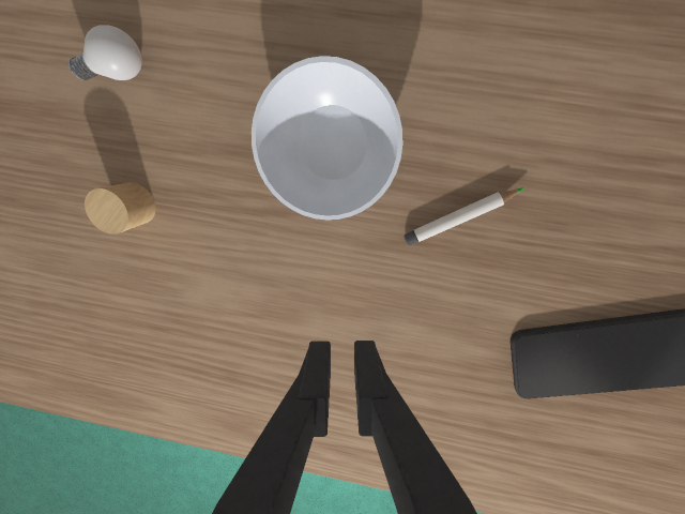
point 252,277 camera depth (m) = 0.281
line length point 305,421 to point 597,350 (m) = 0.272
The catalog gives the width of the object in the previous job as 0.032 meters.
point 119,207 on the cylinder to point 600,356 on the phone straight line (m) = 0.397
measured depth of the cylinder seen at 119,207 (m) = 0.238
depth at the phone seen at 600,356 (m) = 0.256
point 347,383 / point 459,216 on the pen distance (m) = 0.193
